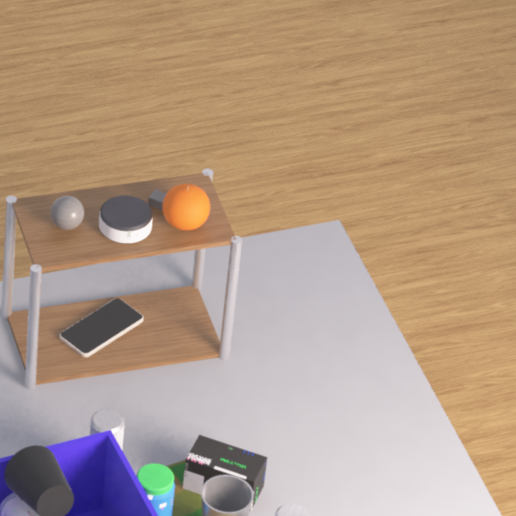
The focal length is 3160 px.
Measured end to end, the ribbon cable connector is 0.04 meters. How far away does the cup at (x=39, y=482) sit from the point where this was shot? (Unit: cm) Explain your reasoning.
Actual span ≈ 12.2 cm
Opposite edges: (15, 454), (69, 509)
Span in the image = √((69 - 15)² + (509 - 454)²) = 77 px
Distance = focal length · actual span / span in the image = 3160 · 12.2 / 77 = 500.7 cm
